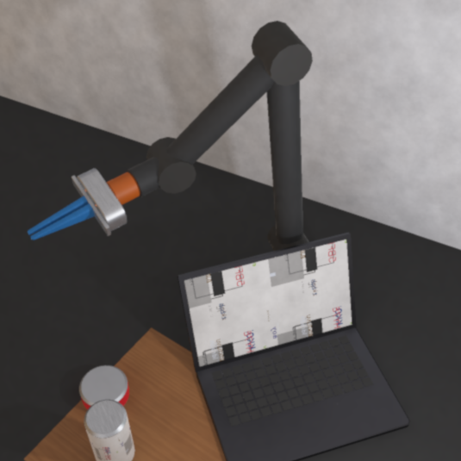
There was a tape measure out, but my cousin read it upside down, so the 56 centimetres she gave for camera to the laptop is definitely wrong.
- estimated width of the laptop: 32 centimetres
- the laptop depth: 121 centimetres
